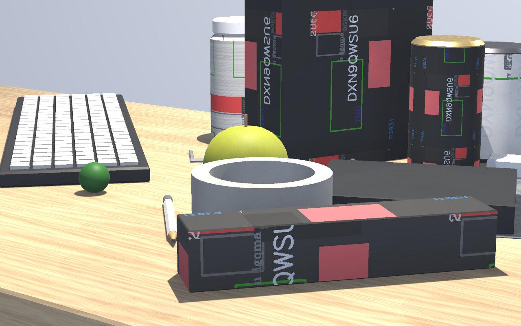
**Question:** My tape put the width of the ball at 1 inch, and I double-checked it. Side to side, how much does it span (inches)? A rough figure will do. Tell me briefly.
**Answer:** 1 inch

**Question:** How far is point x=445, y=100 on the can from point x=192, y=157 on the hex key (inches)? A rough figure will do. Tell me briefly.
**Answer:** 10 inches

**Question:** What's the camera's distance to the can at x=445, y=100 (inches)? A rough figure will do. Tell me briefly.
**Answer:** It's 37 inches away.

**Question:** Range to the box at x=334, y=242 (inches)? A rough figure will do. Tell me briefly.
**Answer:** The camera is 27 inches from the box at x=334, y=242.

